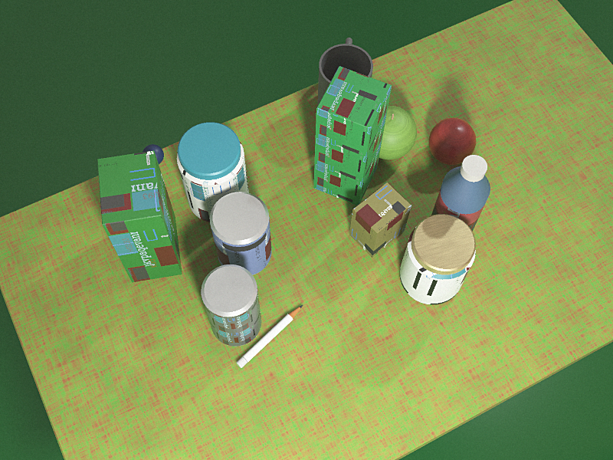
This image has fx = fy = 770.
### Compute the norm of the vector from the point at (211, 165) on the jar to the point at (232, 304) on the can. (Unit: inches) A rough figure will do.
Around 7in

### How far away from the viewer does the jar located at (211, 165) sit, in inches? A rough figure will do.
Around 38in

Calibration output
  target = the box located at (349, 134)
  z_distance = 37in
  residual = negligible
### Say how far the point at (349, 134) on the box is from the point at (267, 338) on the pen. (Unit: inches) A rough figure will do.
Around 11in

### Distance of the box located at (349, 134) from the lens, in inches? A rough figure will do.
37in

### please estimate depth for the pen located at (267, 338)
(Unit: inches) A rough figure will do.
Around 39in

